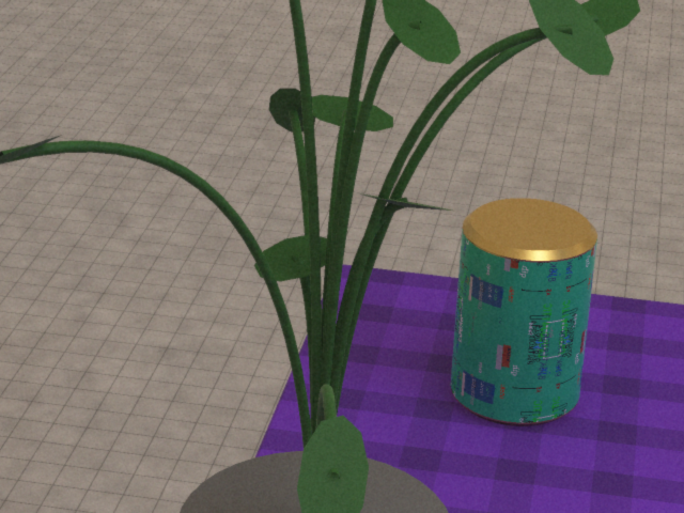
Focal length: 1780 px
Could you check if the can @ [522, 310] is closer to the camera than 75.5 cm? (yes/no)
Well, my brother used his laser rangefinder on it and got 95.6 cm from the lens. no
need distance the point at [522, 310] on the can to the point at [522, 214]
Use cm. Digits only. 5.9
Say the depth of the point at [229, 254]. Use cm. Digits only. 307.7
